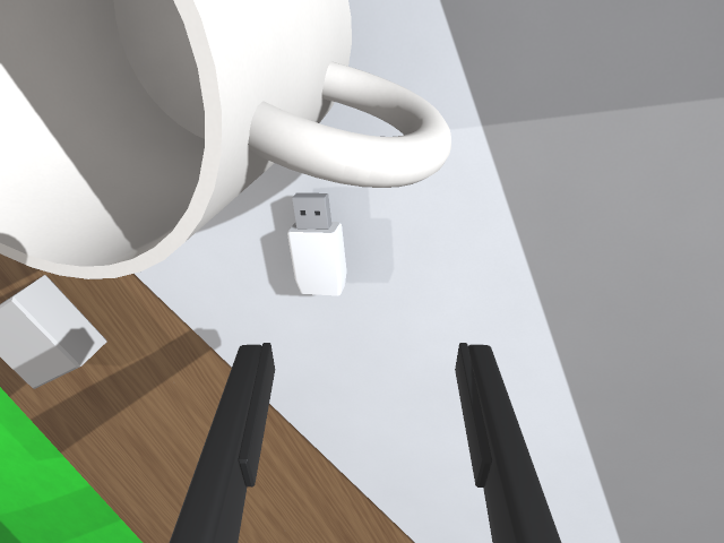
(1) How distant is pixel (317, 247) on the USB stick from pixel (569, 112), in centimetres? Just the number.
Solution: 9.1
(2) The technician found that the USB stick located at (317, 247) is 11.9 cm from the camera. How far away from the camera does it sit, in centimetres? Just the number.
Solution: 11.9
